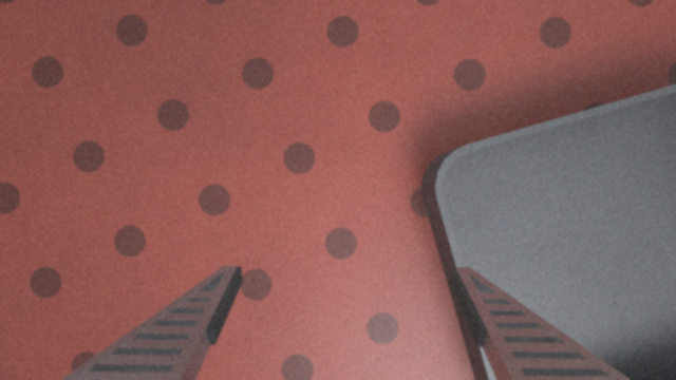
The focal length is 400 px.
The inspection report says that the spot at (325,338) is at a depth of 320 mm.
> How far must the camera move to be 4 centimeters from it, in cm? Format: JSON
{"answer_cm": 28}
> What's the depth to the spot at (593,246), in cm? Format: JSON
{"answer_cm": 31.4}
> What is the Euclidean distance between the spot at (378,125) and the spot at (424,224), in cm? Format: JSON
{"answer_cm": 8.6}
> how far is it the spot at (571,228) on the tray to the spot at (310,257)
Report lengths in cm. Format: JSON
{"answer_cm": 20.6}
